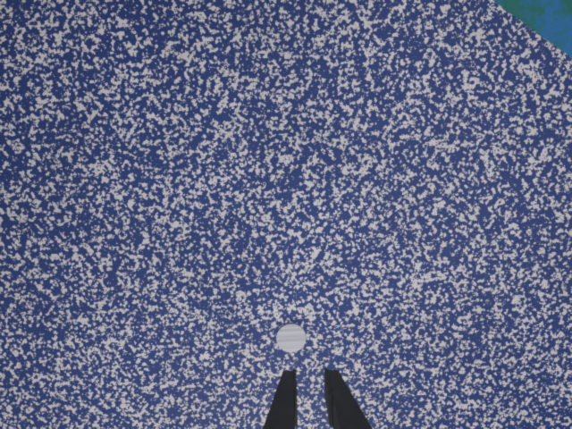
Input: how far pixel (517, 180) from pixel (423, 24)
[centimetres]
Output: roughly 11.2 centimeters
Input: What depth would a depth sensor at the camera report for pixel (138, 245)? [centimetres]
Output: roughly 22.7 centimeters
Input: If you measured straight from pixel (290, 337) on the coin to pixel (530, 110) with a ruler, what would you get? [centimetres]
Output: roughly 20.6 centimeters
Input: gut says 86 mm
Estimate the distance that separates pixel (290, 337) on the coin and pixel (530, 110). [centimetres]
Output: roughly 20.6 centimeters
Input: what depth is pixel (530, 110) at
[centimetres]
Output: roughly 21.7 centimeters
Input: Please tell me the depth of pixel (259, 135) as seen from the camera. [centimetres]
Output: roughly 21.8 centimeters
